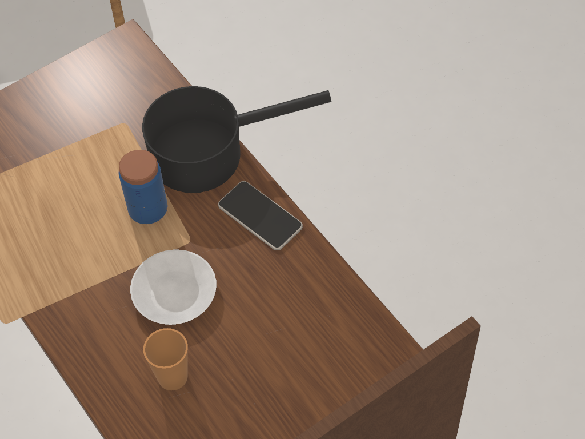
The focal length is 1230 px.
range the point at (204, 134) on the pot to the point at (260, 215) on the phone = 0.2 m.
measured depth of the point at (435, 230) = 3.2 m.
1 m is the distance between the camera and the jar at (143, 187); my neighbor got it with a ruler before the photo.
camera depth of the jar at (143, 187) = 1 m.
